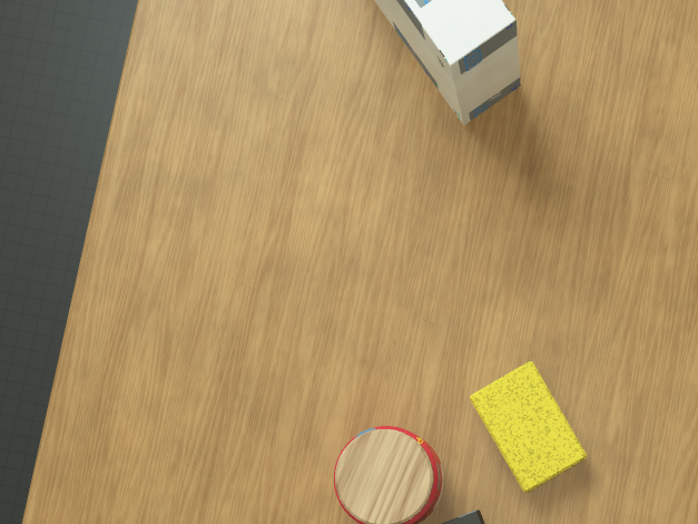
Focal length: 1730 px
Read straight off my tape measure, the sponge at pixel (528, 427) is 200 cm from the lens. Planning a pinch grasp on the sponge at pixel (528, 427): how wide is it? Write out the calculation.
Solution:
Depth ≈ 200.0 cm (from the question)
Opposite edges: (496, 445), (559, 409)
Span in pixels = √((559 - 496)² + (445 - 409)²) = 73 px
True span = depth × span in pixels / focal length = 200.0 × 73 / 1730 = 8.4 cm
